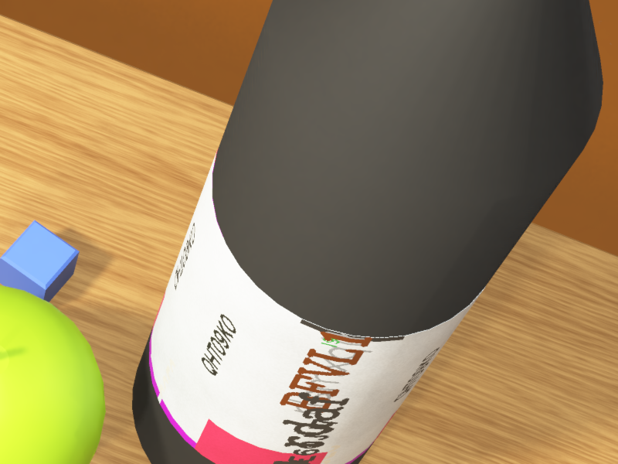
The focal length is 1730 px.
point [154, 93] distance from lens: 27.2 in
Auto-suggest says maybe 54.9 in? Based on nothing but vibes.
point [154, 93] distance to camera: 27.2 in
